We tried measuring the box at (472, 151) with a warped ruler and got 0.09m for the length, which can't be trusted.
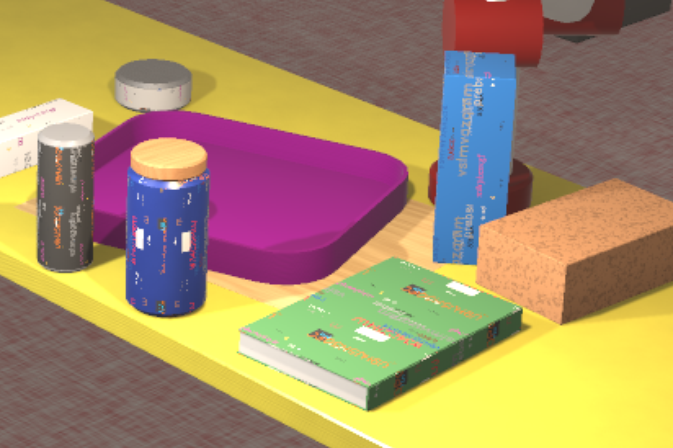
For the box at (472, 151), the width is 0.07m.
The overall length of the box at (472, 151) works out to 0.2m.
